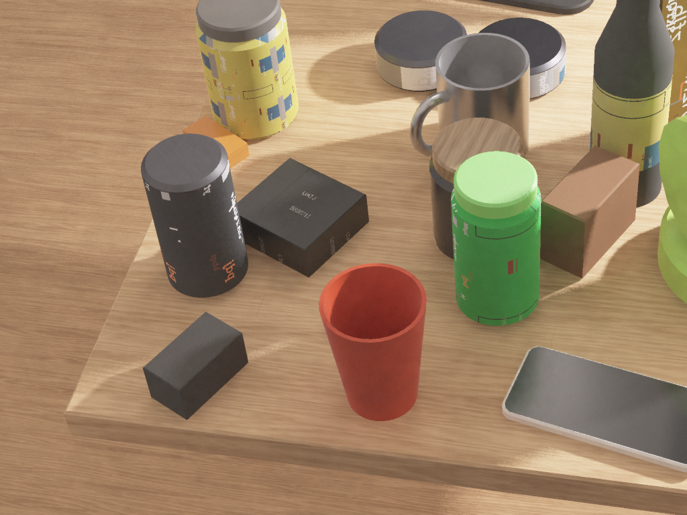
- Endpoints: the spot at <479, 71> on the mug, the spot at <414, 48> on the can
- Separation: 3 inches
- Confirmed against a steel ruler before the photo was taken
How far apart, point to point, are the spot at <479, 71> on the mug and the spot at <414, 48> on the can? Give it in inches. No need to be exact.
3 inches
